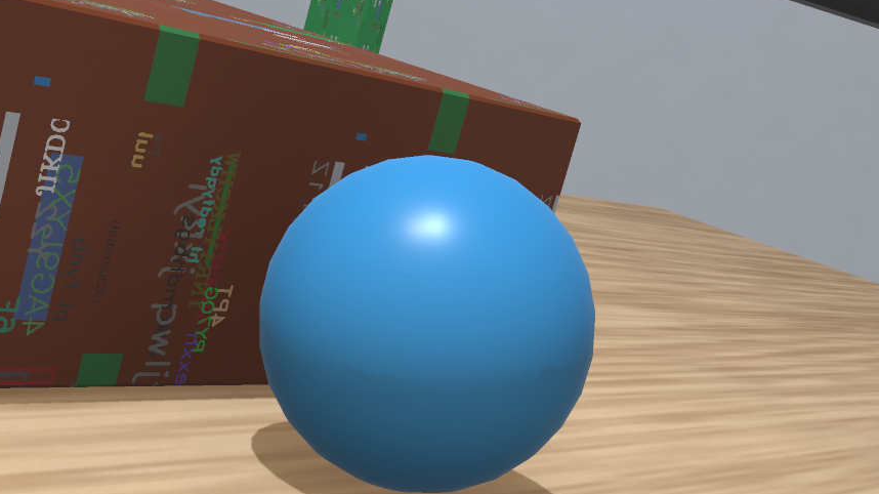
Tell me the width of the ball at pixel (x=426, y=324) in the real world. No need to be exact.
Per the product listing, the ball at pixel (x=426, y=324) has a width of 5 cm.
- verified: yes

5 cm

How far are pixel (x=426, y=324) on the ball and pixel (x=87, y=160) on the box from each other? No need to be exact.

6 cm

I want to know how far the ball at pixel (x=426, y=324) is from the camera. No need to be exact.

22 cm

